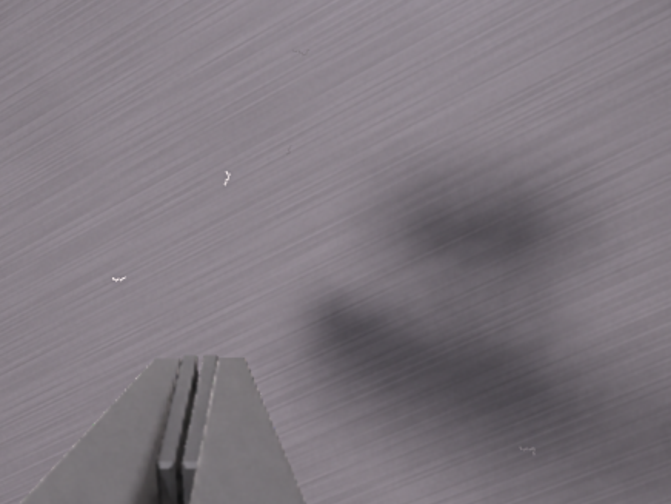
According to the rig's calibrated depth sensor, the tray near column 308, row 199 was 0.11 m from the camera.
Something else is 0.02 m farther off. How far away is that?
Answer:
0.13 m
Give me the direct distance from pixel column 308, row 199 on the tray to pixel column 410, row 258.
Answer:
0.02 m
